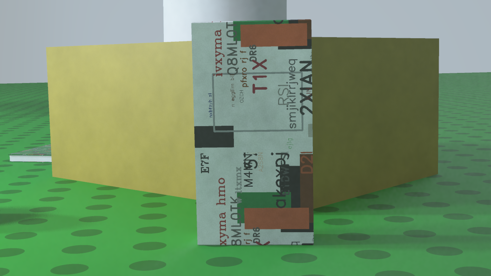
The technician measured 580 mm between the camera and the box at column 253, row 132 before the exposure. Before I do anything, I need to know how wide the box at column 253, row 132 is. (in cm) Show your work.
Distance ≈ 58.0 cm (given)
Edges: (194, 134), (312, 132)
Span in the image = √((312 − 194)² + (134 − 132)²) = 118 px
Focal length ≈ 730 px
True span = distance × span in the image ÷ focal length = 58.0 × 118 ÷ 730 = 9.4 cm
